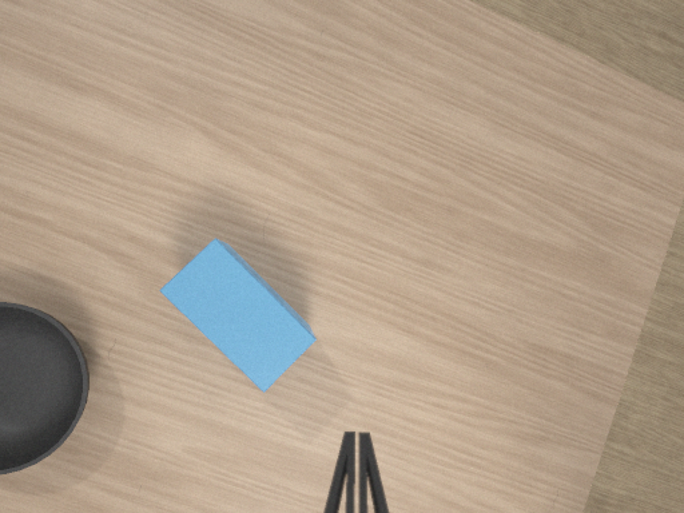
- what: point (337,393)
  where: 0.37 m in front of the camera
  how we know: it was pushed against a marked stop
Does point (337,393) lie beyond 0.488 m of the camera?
no
